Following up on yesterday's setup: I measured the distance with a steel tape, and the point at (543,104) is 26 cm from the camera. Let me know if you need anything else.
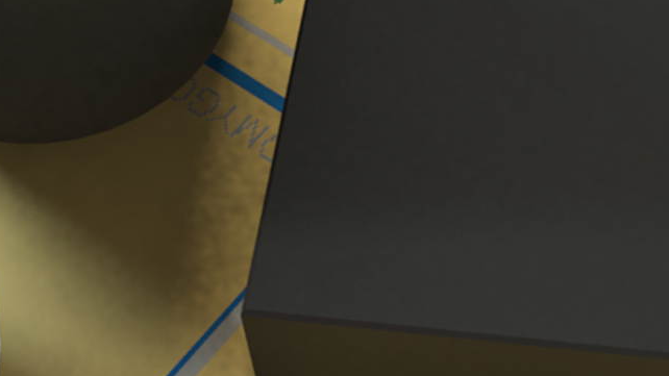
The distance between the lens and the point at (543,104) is 26 cm.
